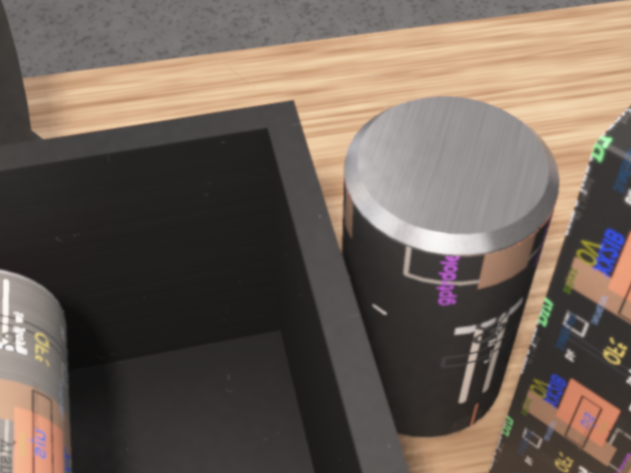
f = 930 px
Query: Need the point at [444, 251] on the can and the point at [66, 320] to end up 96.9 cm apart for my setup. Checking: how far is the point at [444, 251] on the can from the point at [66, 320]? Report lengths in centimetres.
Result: Roughly 15.7 cm.
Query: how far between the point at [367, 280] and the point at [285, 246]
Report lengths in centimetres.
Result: roughly 3.1 cm
